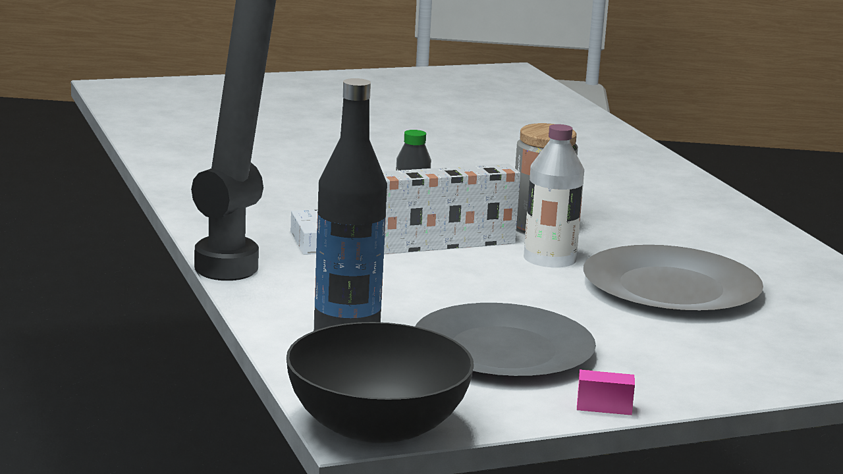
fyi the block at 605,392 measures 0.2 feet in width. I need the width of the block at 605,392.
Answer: 0.2 feet
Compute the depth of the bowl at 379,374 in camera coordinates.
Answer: That's 6.1 feet.
